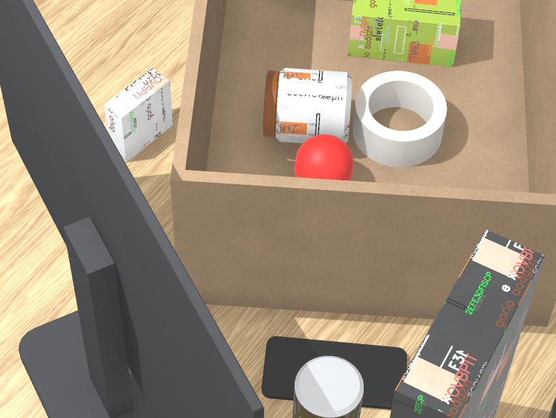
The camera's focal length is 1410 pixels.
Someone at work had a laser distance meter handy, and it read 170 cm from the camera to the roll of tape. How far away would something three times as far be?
510 cm
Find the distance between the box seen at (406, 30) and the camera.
171 cm
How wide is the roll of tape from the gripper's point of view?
11 cm
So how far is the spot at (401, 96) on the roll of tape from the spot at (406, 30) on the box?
8 cm
